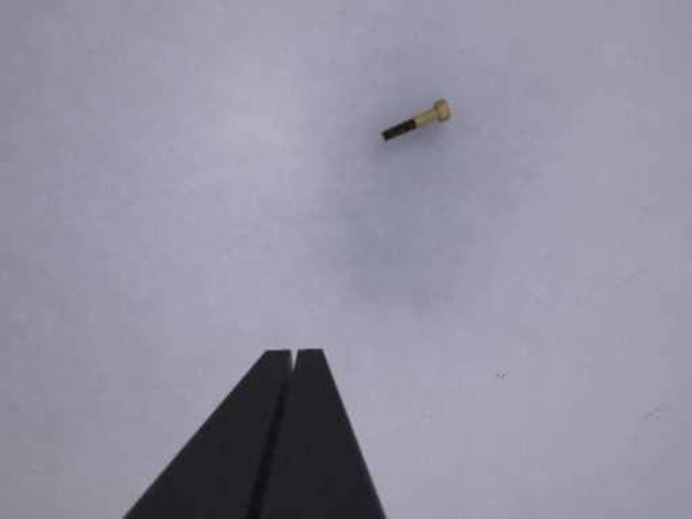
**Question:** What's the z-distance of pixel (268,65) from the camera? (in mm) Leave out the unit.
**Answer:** 132

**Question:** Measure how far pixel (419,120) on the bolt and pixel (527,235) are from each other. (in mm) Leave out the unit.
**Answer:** 60

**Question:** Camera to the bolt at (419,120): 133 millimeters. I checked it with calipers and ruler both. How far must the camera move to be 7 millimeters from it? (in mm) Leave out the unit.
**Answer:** 126

